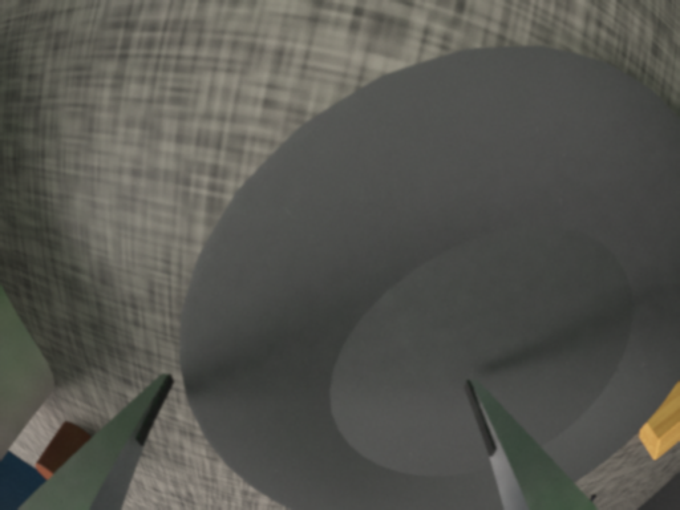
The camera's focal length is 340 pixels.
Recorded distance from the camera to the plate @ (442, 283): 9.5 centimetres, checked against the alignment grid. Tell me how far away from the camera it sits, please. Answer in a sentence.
Along the camera's viewing axis, the plate @ (442, 283) is 9.5 centimetres out.
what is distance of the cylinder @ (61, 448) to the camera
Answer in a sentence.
The distance between the lens and the cylinder @ (61, 448) is 12.5 centimetres.
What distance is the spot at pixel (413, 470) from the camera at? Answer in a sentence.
The spot at pixel (413, 470) sits 13.5 centimetres from the camera.
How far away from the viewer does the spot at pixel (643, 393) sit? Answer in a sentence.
The range from the camera to the spot at pixel (643, 393) is 11 centimetres.
